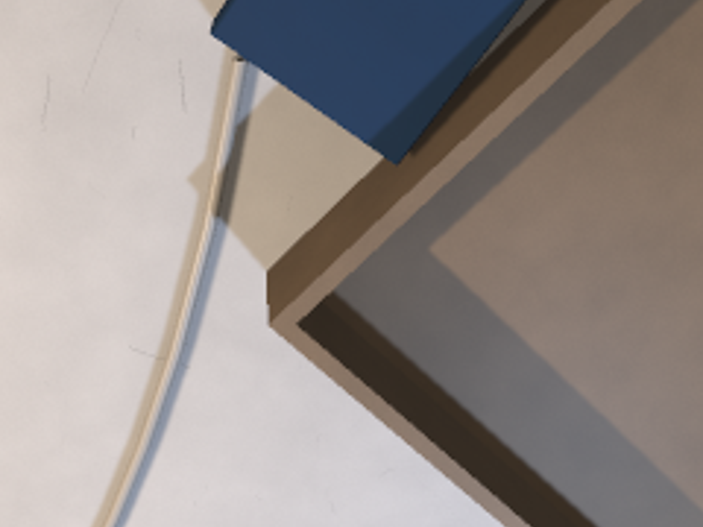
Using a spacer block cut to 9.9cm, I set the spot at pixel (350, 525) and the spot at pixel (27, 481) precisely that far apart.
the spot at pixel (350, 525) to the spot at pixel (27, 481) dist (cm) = 9.9
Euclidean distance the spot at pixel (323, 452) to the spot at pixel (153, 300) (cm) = 7
